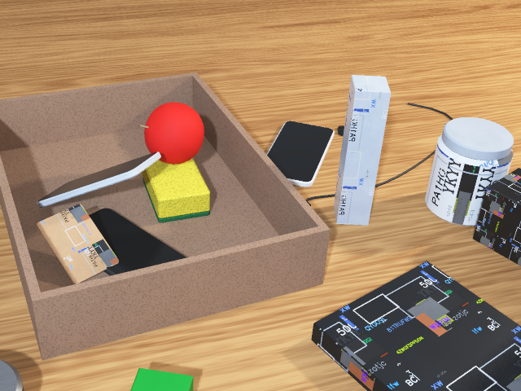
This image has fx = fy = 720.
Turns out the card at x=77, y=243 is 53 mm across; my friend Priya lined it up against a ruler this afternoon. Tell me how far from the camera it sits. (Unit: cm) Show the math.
Actual size ≈ 5.3 cm (your figure)
Opposite edges: (56, 256), (97, 230)
Size in pixels = √((97 - 56)² + (256 - 230)²) = 49 px
Distance = focal length × actual size / size in pixels = 720 × 5.3 / 49 = 77.9 cm
